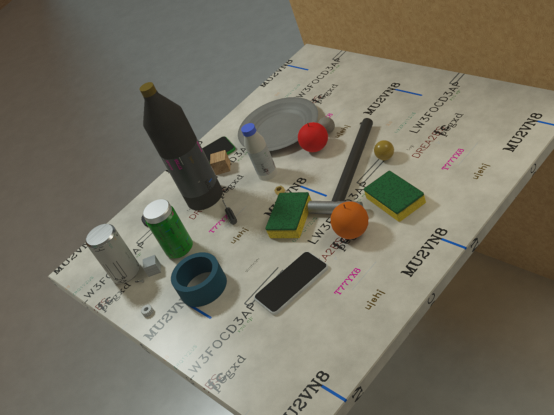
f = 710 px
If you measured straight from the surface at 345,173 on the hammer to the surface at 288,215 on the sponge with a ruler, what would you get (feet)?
0.5
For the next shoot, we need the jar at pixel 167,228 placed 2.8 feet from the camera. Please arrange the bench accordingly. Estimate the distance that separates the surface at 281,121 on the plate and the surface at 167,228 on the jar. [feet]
1.5
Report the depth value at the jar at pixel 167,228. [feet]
4.7
